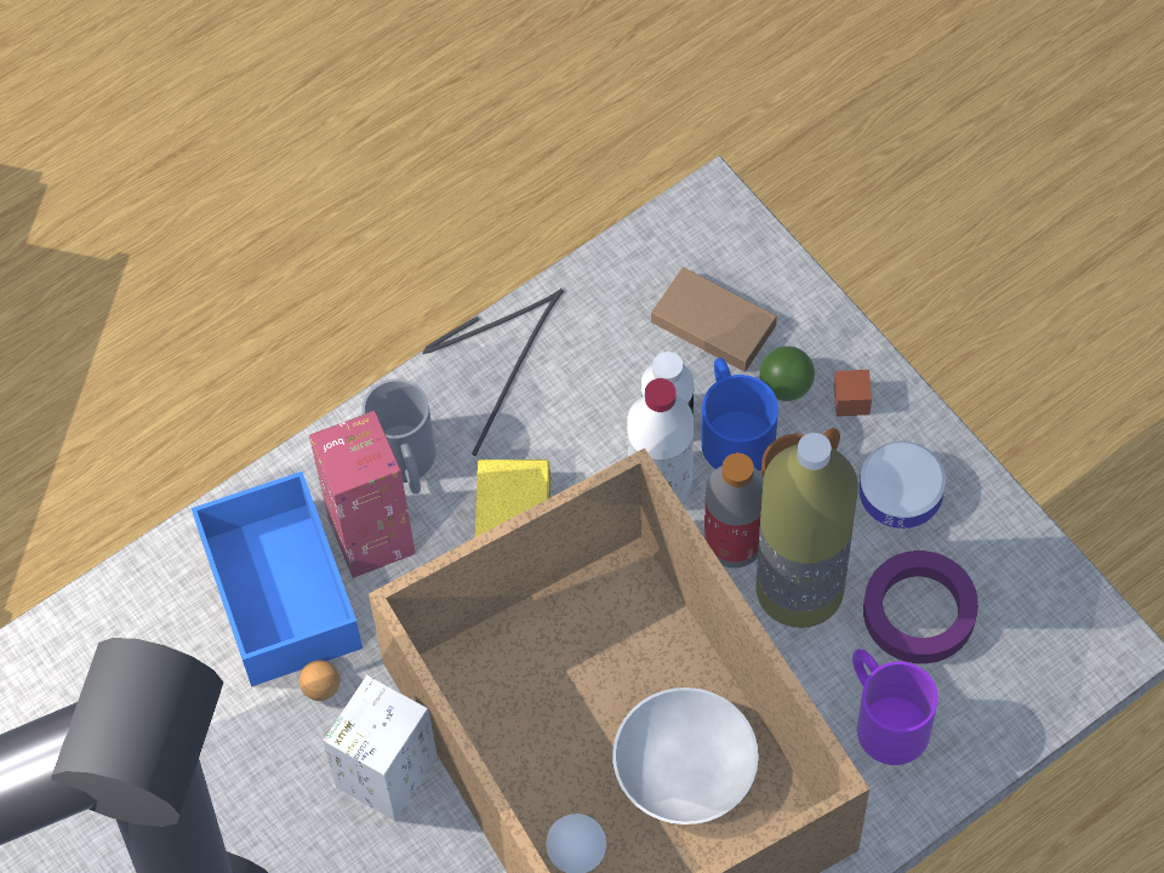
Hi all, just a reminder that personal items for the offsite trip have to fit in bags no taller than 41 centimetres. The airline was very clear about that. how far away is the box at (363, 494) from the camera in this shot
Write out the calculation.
True span: about 8.1 cm
Edge pixels: (326, 508), (401, 479)
Apparent span = sqrt((401 - 326)^2 + (508 - 479)^2) = 80 px
Focal length: about 3000 px
Distance from the camera = focal length * true span / apparent span = 3000 * 8.1 / 80 = 303.8 cm
